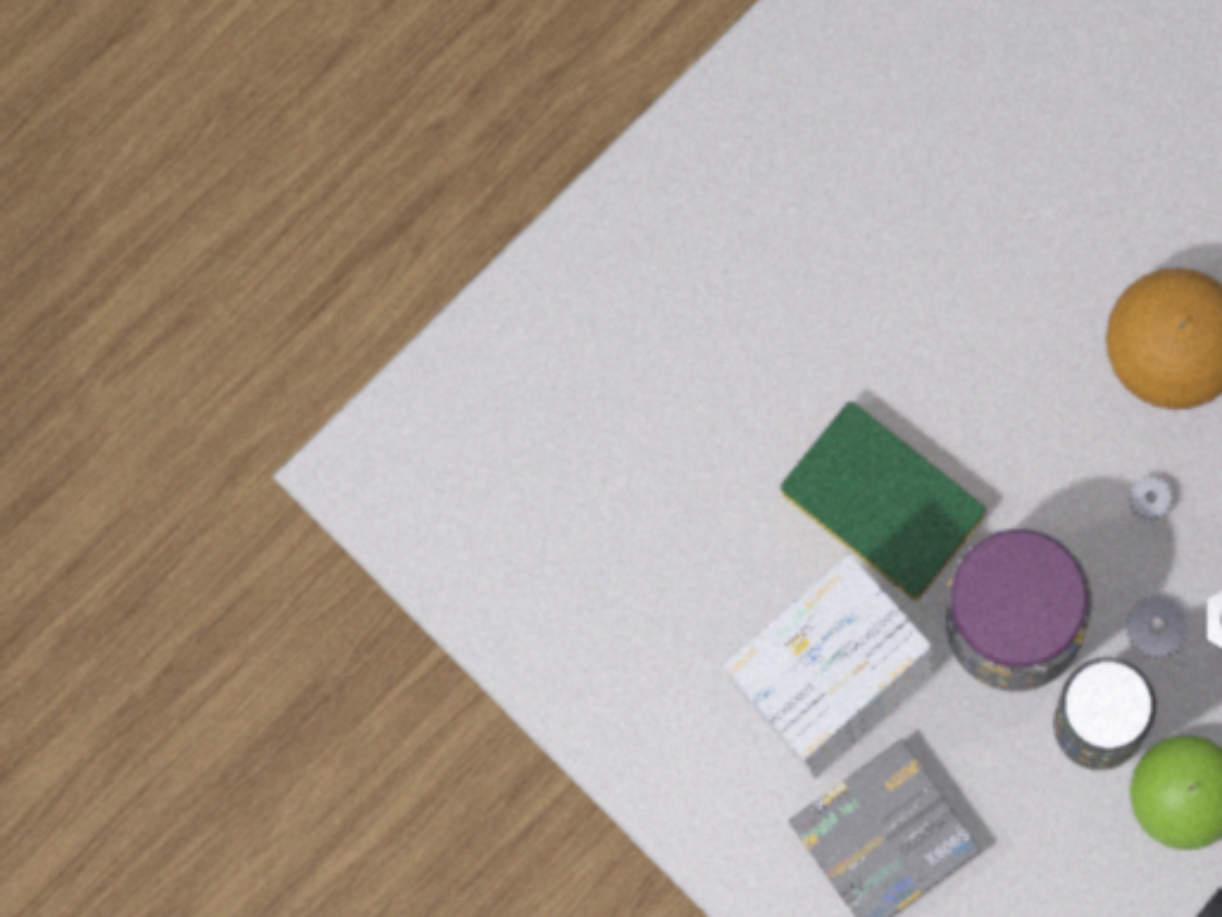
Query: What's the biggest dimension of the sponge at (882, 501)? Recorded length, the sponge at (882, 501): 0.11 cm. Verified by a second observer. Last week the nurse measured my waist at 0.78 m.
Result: It looks closer to 0.11 m, so I'd double-check that 0.11 cm.
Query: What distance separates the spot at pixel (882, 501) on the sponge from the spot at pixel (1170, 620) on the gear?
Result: around 0.18 m
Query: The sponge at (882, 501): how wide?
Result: around 0.07 m
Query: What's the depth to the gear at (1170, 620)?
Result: around 2.15 m
